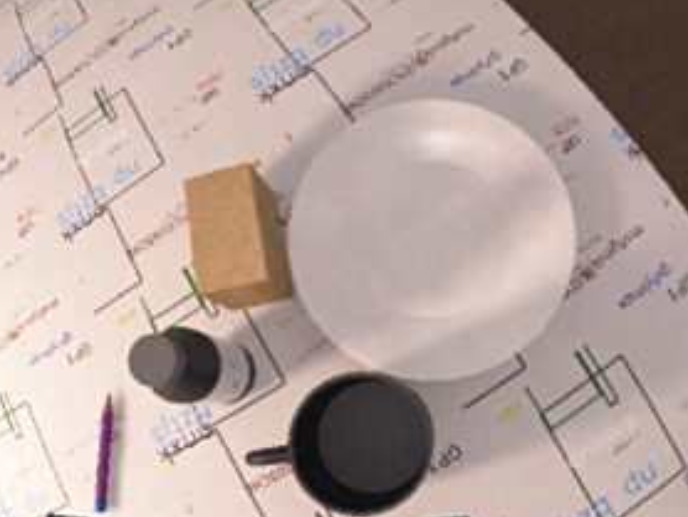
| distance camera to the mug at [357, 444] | 38.8 centimeters |
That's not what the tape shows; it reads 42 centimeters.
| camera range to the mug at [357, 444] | 42 centimeters |
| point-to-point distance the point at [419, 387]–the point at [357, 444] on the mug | 6.2 centimeters |
